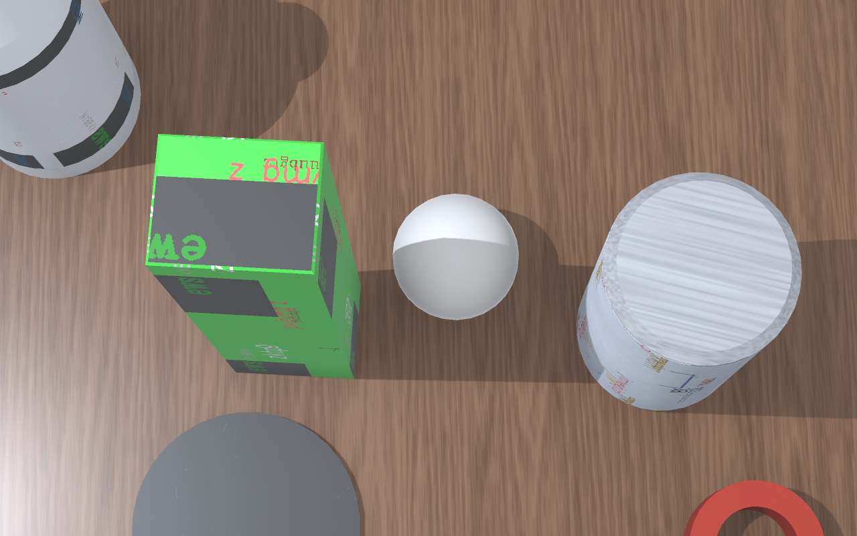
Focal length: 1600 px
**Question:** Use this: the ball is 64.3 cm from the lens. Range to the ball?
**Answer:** 64.3 cm.

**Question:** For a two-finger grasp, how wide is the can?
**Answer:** About 6.8 cm.

